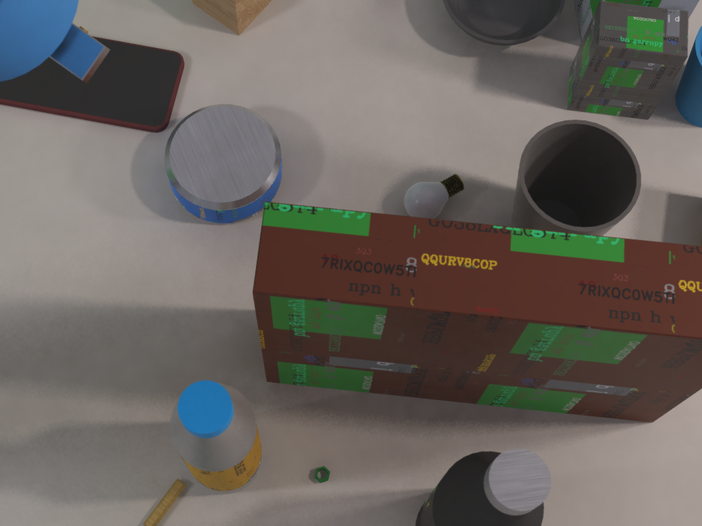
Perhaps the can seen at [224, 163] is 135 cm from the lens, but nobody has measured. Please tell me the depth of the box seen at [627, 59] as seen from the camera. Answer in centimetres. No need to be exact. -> 78 cm
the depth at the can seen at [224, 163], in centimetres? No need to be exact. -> 80 cm
